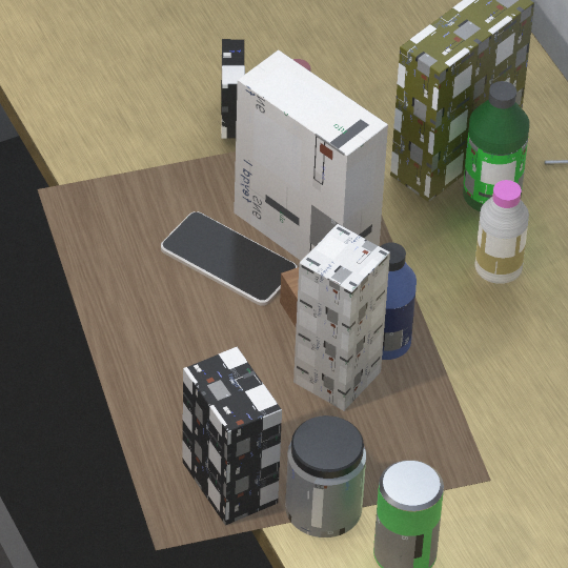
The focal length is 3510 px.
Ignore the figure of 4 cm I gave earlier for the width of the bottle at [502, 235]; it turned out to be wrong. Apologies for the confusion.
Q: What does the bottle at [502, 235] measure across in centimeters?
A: 5 cm
